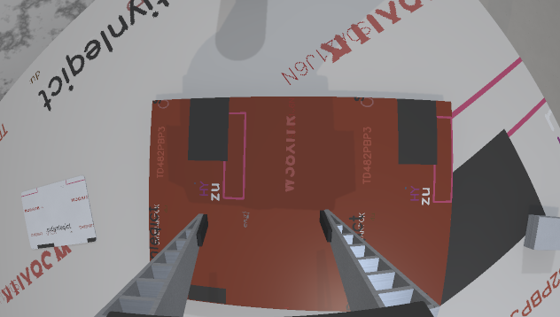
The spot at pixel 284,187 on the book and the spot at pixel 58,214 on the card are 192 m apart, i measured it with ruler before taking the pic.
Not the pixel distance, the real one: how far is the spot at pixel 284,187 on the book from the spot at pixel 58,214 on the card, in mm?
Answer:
It looks closer to 192mm, so I'd double-check that 192 m.
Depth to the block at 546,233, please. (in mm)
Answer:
The block at 546,233 sits about 178mm away.
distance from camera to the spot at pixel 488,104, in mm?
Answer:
Around 200mm.
